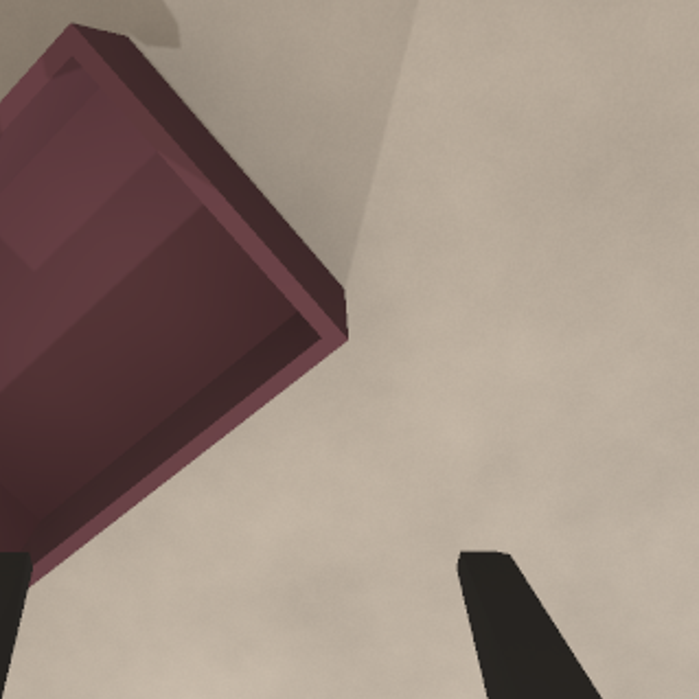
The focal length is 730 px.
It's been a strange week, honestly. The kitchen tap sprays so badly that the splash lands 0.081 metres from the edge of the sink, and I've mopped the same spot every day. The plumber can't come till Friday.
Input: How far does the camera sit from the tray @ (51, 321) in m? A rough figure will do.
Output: 0.2
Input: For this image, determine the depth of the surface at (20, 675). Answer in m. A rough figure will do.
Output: 0.25
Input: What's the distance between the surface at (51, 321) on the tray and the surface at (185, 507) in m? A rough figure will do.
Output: 0.07
